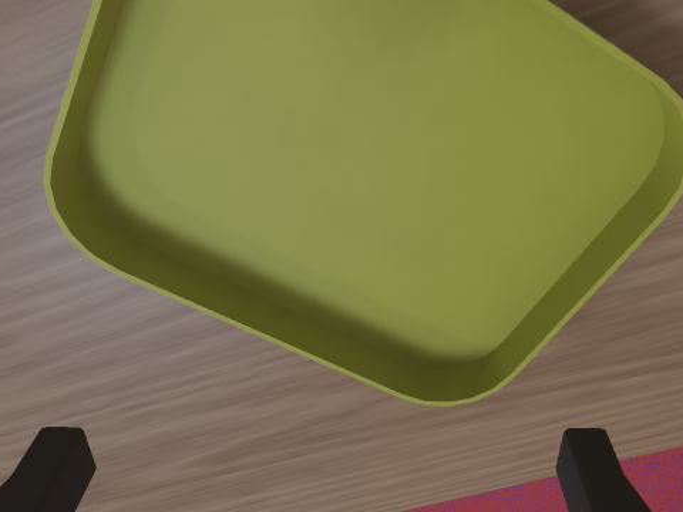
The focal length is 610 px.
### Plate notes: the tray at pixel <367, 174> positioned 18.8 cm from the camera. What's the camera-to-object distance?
18.8 cm

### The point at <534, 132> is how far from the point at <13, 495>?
~15.2 cm

